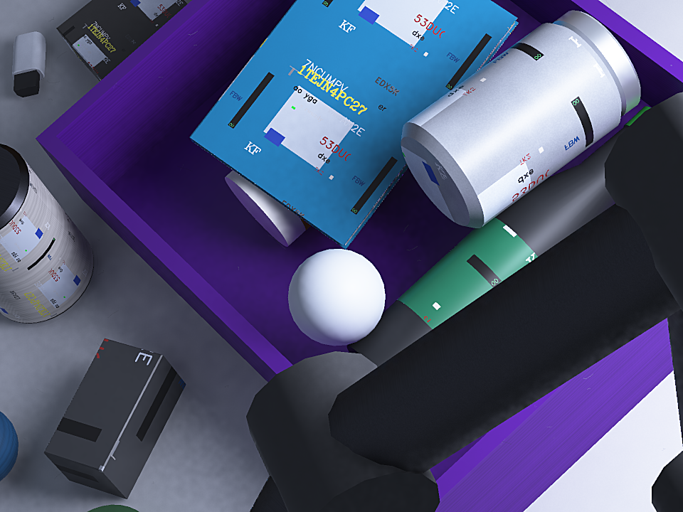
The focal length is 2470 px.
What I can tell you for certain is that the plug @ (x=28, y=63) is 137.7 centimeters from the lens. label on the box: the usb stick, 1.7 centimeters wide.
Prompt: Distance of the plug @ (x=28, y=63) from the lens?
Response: 137.7 centimeters.

